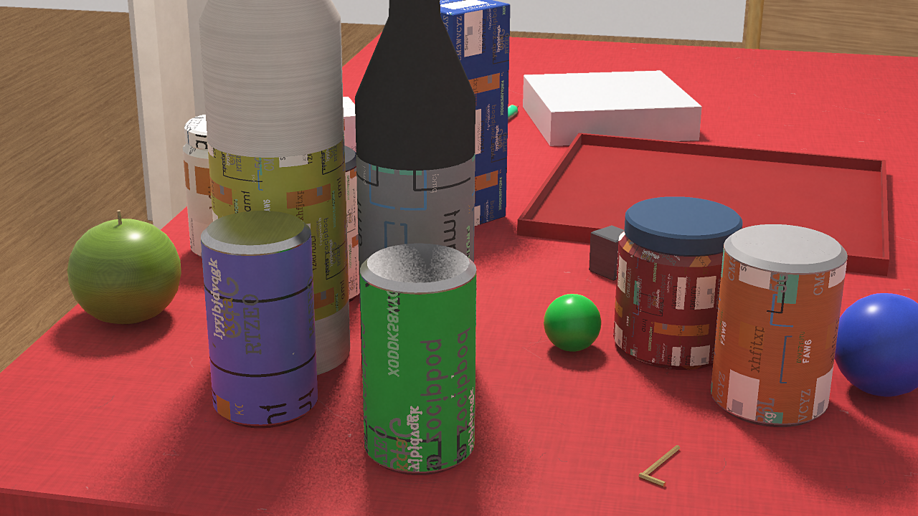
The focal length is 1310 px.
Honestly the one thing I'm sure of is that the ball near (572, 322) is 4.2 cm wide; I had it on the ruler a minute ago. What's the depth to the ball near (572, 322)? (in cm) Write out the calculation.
Real size = 4.2 cm (given)
Edges: (543, 322), (600, 322)
Size in the image = 600 - 543 = 57 px
Depth = focal length * real size / size in the image = 1310 * 4.2 / 57 = 96.5 cm
